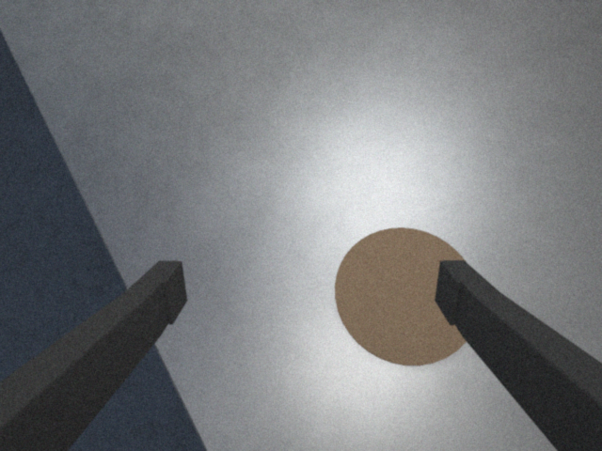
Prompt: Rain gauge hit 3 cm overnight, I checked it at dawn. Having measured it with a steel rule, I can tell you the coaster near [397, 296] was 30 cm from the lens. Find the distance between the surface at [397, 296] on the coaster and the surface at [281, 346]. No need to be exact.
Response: 11 cm

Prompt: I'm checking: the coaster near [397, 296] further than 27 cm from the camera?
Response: Yes

